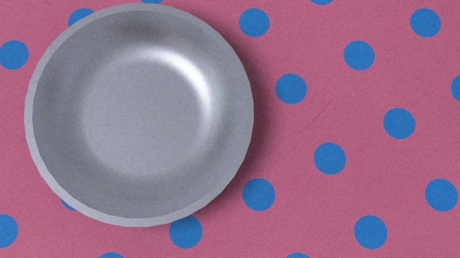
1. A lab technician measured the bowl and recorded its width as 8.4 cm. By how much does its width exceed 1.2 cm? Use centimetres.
7.2 cm.
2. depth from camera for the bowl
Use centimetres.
Around 31.3 cm.
